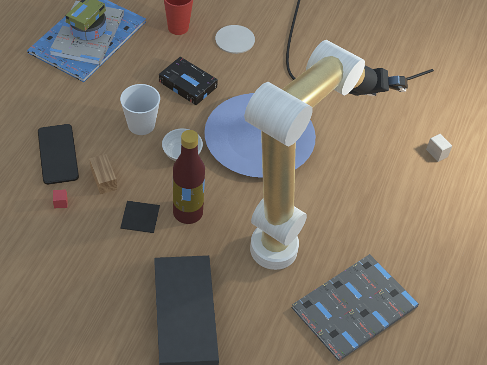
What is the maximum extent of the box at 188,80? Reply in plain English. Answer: Around 0.11m, longest side.
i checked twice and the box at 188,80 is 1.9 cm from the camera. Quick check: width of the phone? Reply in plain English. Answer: Roughly 0.07m.
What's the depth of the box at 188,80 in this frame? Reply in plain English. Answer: I think there's been a mix-up: it looks like 1.9m, not 1.9 cm.
